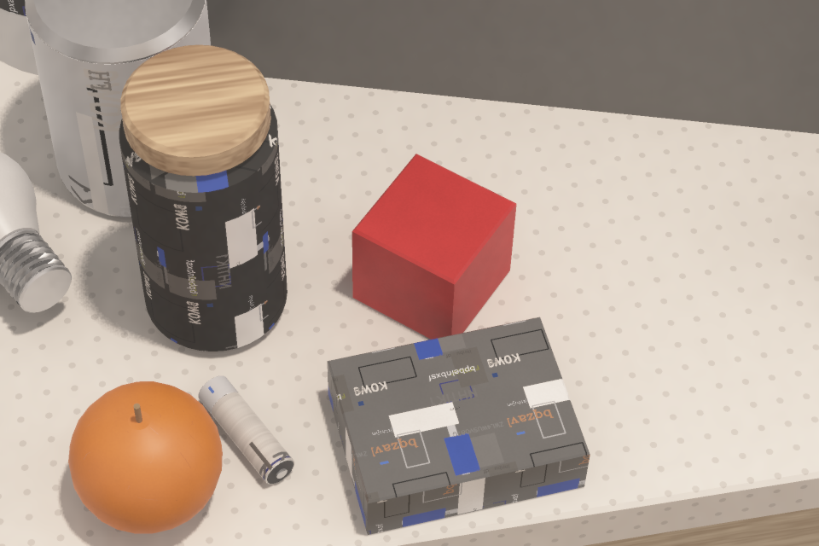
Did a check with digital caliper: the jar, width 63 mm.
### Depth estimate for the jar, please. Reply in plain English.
787 mm.

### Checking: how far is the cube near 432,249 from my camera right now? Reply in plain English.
855 mm.

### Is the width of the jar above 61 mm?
yes

